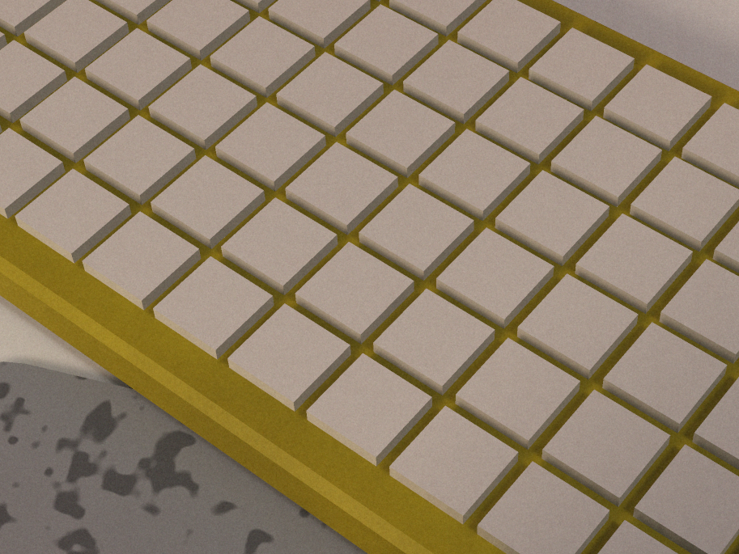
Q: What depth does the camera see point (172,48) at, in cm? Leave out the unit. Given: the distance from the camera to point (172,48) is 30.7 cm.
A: 30.7
